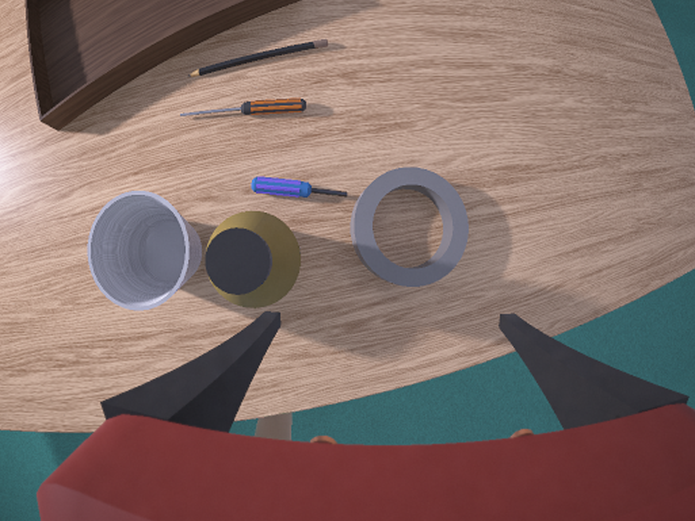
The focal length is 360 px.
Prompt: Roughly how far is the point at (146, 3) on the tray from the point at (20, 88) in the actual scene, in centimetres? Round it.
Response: It's about 19 cm.

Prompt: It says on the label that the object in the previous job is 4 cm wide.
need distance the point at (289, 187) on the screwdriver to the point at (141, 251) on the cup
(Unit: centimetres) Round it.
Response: 15 cm or so.

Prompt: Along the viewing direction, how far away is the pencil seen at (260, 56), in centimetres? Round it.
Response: Somewhere near 31 cm.

